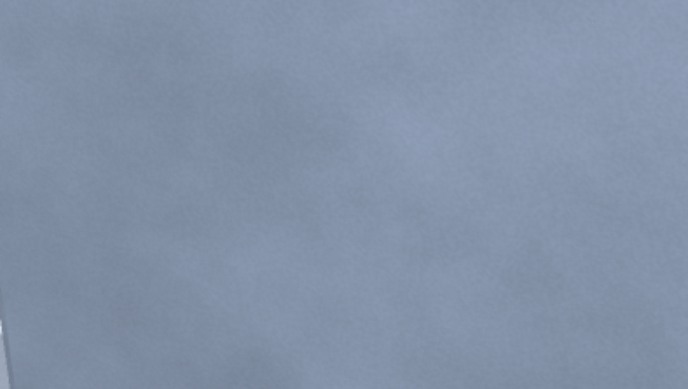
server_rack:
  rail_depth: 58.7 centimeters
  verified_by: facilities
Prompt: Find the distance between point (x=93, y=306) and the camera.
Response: About 42.1 centimeters.

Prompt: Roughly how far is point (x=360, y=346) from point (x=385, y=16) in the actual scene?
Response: About 7.2 centimeters.

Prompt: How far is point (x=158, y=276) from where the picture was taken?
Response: About 40.7 centimeters.

